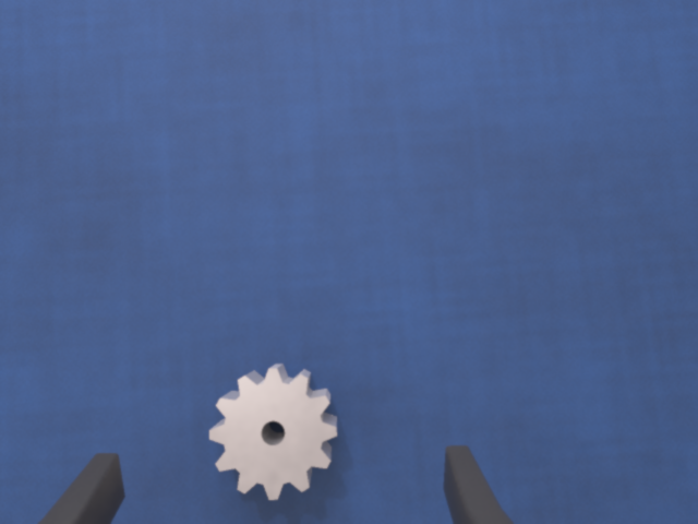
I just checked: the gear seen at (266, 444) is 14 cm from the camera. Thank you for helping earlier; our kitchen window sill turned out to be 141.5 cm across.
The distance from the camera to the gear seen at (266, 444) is 14 cm.
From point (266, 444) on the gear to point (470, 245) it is 8.5 cm.
